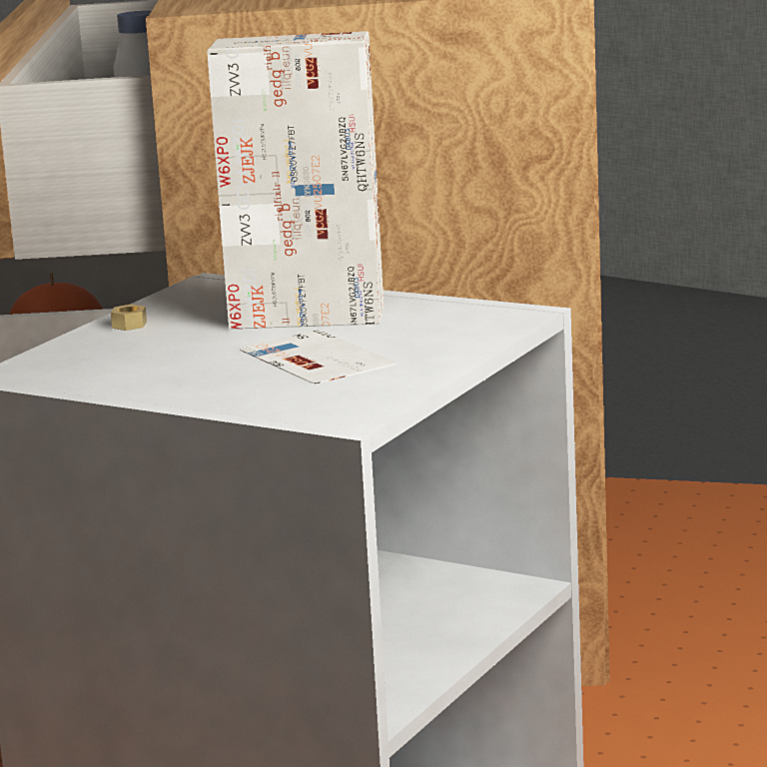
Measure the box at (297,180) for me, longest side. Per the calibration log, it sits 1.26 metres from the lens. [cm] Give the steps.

Depth ≈ 126.0 cm (from the question)
Edges: (287, 35), (303, 326)
Size in the image = √((303 − 287)² + (326 − 35)²) = 291 px
Focal length ≈ 2170 px
True size = depth × size in the image ÷ focal length = 126.0 × 291 ÷ 2170 = 16.9 cm
